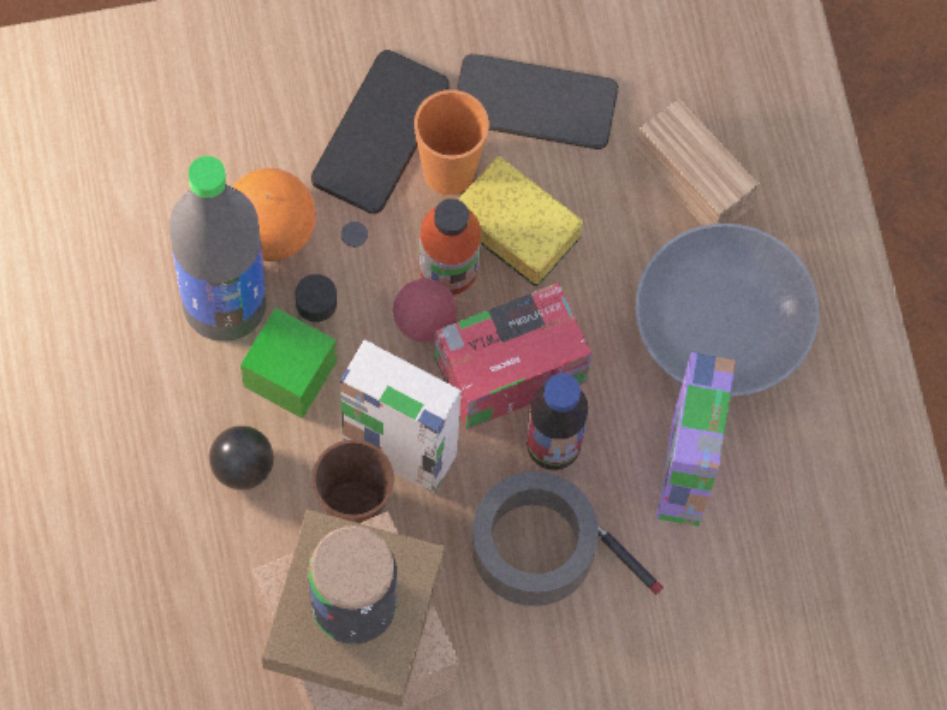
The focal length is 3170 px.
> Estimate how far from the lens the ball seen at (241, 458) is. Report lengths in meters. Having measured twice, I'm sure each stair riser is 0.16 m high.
2.74
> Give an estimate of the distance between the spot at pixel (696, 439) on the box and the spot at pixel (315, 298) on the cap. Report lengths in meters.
0.4
